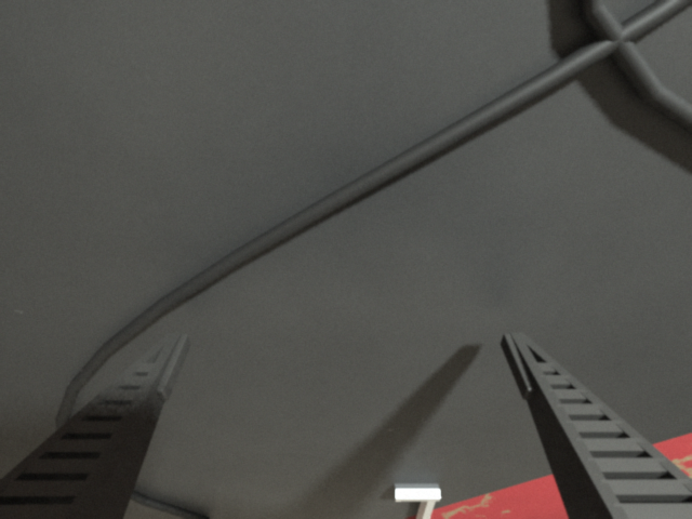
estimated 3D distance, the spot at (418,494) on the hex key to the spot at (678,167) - 16.5 cm.
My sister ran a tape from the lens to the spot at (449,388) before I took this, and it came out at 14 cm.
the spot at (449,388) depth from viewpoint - 14 cm.
